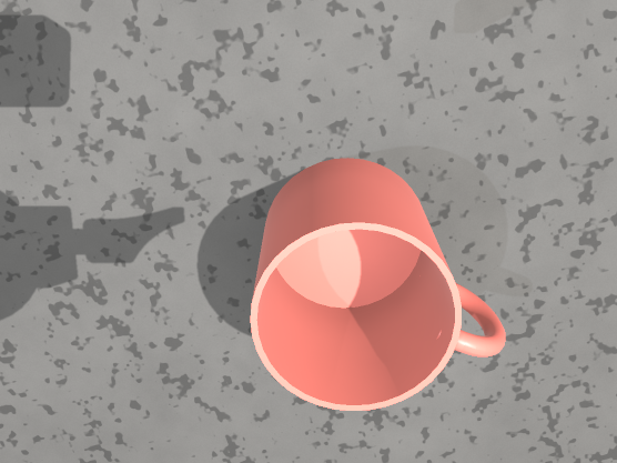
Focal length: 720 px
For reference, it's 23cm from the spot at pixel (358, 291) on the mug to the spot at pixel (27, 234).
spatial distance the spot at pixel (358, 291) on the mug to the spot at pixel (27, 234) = 23cm
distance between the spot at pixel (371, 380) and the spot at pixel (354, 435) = 15cm
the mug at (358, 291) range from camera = 50cm
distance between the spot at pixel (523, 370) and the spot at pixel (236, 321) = 21cm
